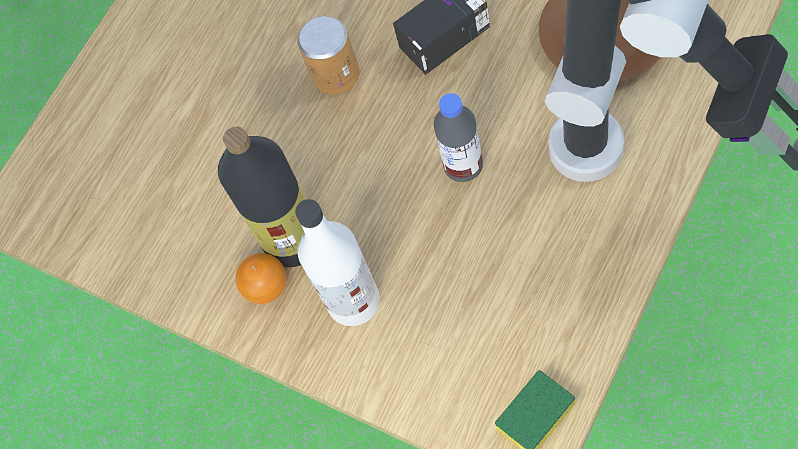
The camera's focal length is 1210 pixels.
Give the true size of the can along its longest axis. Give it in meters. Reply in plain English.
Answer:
The overall length of the can works out to 0.12 m.
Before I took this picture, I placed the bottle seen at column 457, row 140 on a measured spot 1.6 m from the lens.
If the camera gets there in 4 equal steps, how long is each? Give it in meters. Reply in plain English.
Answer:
That would be 0.4 m.
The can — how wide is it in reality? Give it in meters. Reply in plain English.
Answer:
Width-wise, the can comes in at 0.07 m.
